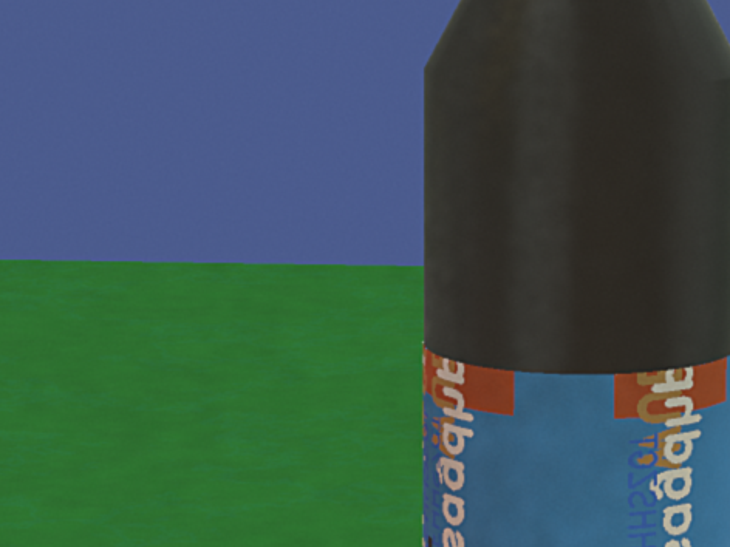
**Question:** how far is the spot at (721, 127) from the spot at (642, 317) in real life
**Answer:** roughly 56 millimeters

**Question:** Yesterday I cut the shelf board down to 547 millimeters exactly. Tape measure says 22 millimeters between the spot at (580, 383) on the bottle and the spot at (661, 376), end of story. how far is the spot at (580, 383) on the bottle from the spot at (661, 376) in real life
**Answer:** 22 millimeters

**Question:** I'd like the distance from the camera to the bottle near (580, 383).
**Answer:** roughly 964 millimeters

